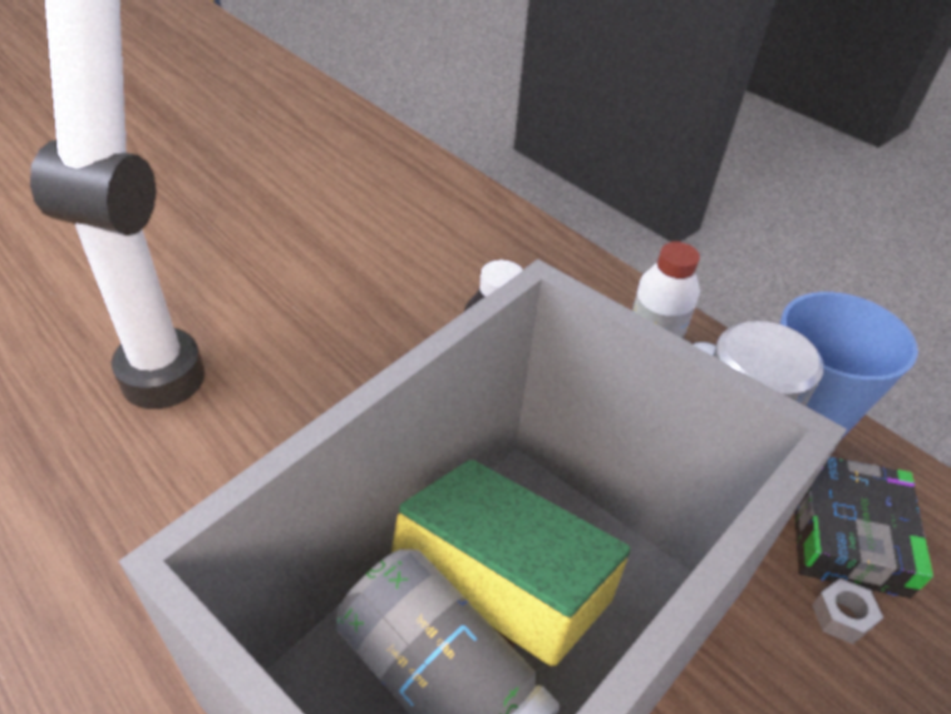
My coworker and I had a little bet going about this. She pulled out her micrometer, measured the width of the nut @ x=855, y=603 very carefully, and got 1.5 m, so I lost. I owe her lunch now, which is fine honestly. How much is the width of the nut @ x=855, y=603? Roughly 1.5 inches. The 1.5 m figure must have the wrong number or unit.
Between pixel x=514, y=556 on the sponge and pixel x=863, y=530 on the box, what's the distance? Around 10.5 inches.
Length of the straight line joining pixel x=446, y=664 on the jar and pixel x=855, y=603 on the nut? Around 12 inches.
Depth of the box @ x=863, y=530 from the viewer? Around 20.3 inches.
